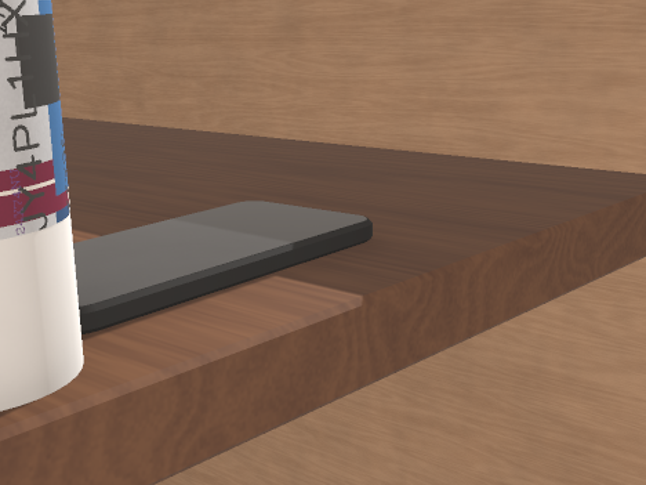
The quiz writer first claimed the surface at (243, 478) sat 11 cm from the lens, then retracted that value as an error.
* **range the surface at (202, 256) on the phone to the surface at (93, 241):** 5 cm
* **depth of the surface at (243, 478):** 116 cm
